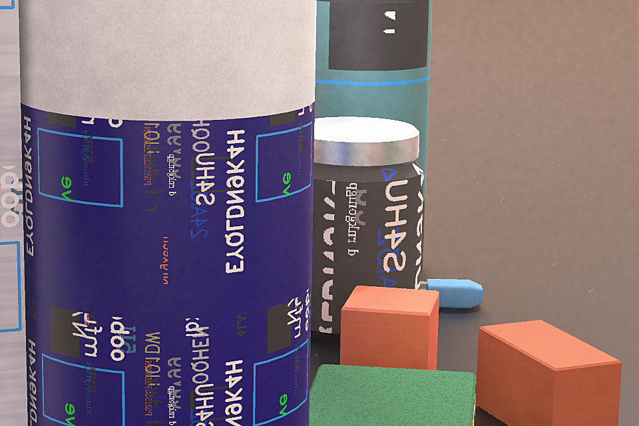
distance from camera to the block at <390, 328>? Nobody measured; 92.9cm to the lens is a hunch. about 68.5cm
